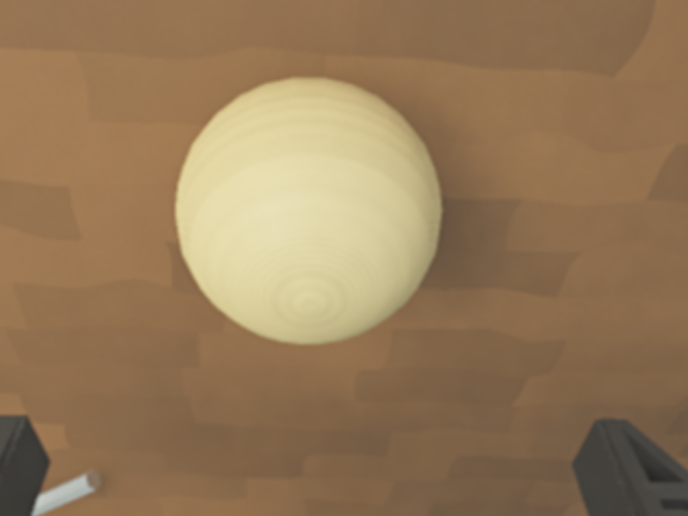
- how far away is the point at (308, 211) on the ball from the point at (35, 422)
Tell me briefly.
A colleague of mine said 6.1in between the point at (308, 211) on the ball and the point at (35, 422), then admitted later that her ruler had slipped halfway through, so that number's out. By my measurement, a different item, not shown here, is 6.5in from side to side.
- ~5.2in
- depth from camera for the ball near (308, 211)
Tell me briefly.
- Roughly 3.3in.
